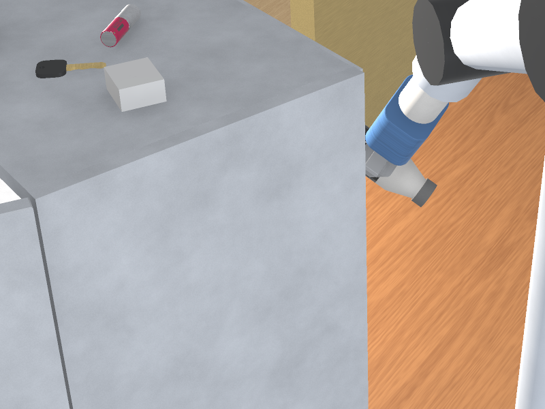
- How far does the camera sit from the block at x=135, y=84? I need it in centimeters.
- Depth: 91.7 cm.
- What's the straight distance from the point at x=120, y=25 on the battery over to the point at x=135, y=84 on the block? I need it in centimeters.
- About 11.1 cm apart.
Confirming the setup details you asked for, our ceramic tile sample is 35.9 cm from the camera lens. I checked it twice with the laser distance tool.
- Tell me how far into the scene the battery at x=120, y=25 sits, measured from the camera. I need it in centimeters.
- Depth: 101.1 cm.
